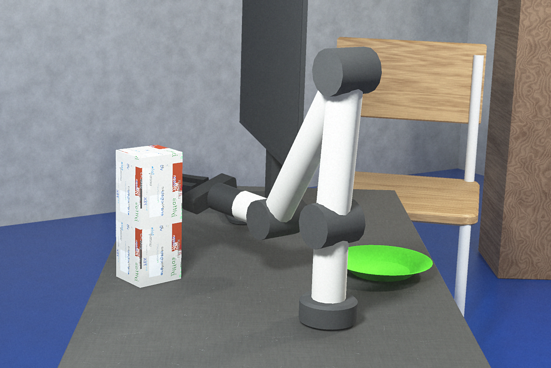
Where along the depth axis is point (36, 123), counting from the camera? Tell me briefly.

I'd estimate 13.3 ft.

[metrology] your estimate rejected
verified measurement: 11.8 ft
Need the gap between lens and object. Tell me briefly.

Using the given value, 11.8 ft.

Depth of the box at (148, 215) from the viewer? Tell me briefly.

The camera is 4.5 ft from the box at (148, 215).

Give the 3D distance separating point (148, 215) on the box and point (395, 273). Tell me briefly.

1.2 ft

